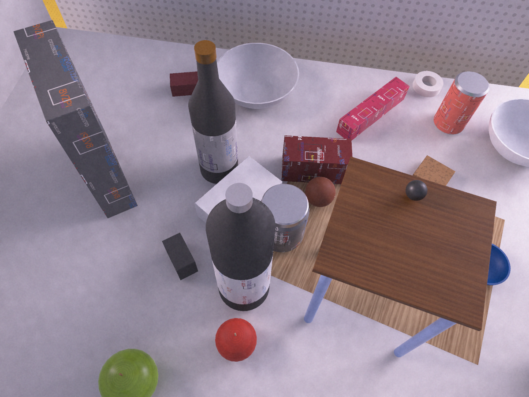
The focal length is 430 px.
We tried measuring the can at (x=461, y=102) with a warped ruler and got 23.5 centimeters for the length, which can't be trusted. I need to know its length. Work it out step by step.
Depth ≈ 87.5 cm
Edges: (441, 130), (479, 73)
Span in pixels = √((479 − 441)² + (130 − 73)²) = 69 px
True span = depth × span in pixels ÷ focal length = 87.5 × 69 ÷ 430 = 14.0 cm
